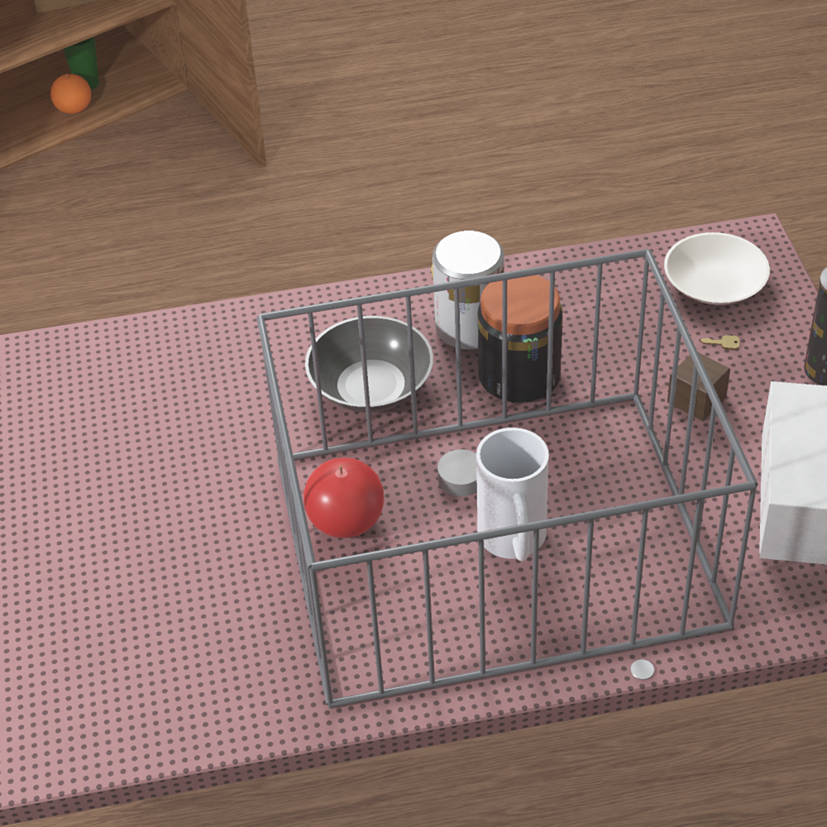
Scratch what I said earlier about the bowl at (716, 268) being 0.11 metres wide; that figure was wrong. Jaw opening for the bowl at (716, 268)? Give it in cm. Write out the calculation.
Depth ≈ 184.4 cm
Opposite edges: (664, 263), (768, 273)
Size in the image = √((768 - 664)² + (273 - 263)²) = 104 px
Focal length ≈ 1690 px
Physical size = depth · size in the image / focal length = 184.4 · 104 / 1690 = 11.3 cm
